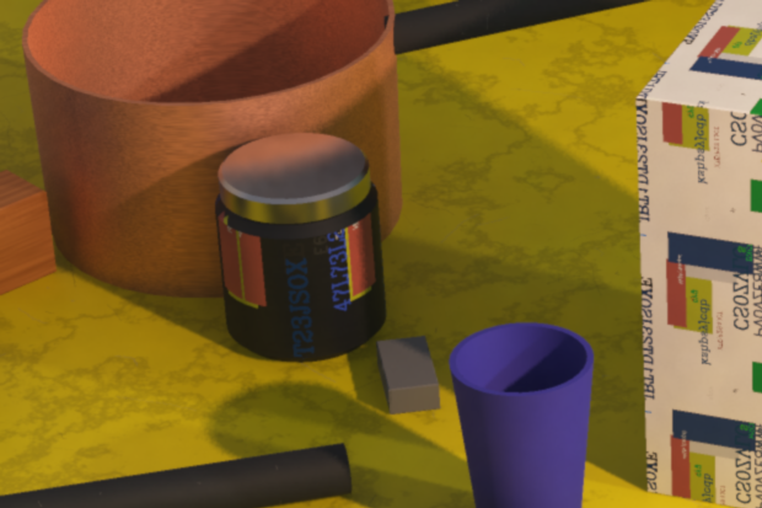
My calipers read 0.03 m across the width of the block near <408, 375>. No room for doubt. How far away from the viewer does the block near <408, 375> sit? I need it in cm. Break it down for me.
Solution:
Physical size: about 3.0 cm (as stated)
Endpoints: (381, 378), (434, 371)
Apparent size = sqrt((434 - 381)^2 + (378 - 371)^2) = 53 px
Focal length: about 3590 px
Distance from the camera = focal length * physical size / apparent size = 3590 * 3.0 / 53 = 203.2 cm
